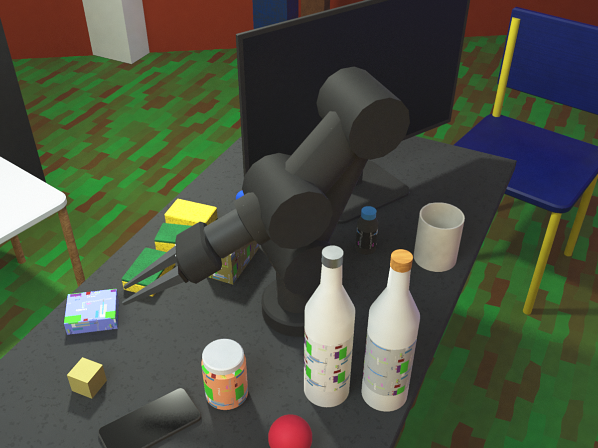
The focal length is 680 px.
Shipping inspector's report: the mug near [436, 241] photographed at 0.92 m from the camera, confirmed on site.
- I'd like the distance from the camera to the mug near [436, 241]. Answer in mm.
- 920 millimeters
